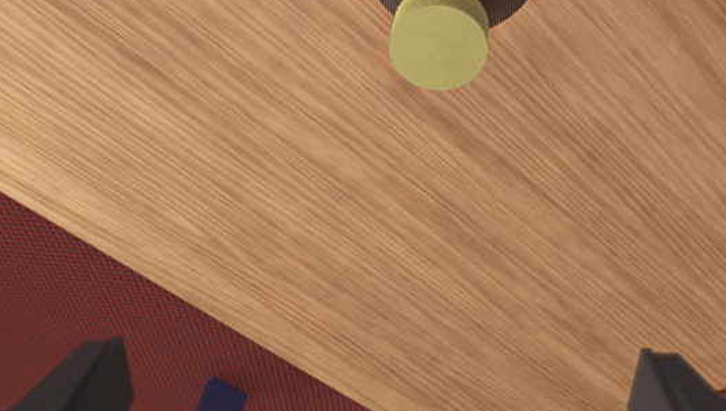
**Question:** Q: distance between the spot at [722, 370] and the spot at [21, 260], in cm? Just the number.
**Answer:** 196.5

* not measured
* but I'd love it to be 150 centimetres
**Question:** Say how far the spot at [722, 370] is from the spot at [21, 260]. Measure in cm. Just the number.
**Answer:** 196.5

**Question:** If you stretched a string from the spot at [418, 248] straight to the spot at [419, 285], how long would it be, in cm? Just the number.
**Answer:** 5.2

